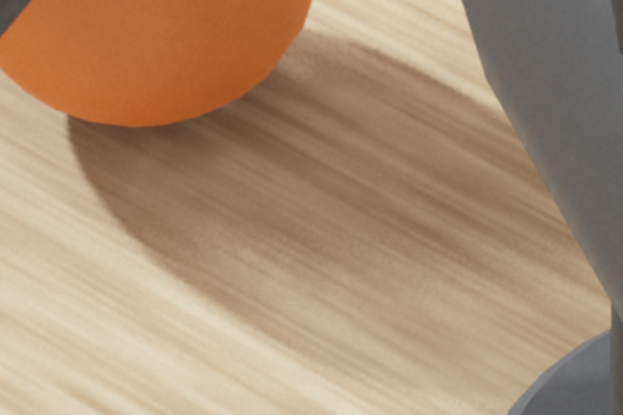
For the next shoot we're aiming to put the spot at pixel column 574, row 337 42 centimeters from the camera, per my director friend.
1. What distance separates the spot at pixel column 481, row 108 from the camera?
Approximately 85.3 centimeters.
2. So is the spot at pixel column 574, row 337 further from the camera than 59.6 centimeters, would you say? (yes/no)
Yes.
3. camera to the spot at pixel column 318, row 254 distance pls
Approximately 82.3 centimeters.
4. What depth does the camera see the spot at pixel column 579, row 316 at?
Approximately 80.7 centimeters.
